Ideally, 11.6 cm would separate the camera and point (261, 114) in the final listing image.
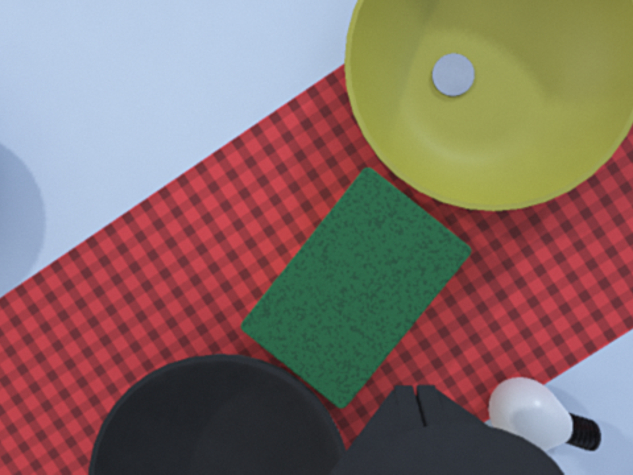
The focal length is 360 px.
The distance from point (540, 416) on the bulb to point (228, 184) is 21.9 cm.
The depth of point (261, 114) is 23 cm.
